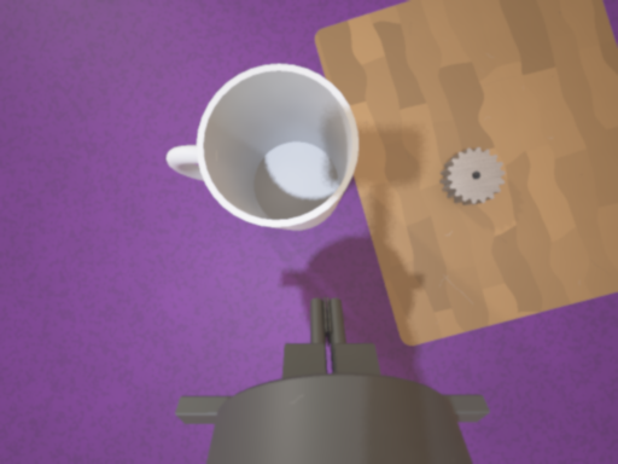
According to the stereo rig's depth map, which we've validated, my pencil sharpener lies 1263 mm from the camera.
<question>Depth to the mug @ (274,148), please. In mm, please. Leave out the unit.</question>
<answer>235</answer>
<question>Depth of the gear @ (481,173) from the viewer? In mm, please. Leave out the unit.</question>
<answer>216</answer>
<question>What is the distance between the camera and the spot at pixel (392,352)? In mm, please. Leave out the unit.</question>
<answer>233</answer>
